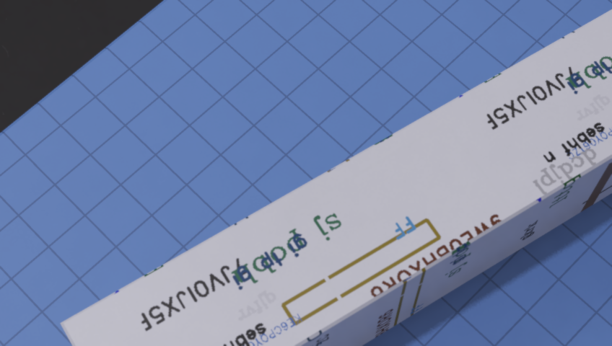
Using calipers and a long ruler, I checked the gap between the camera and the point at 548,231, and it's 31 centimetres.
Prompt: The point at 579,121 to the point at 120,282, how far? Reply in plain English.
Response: 12.9 centimetres

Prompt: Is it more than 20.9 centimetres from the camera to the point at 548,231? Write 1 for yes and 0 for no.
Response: 1

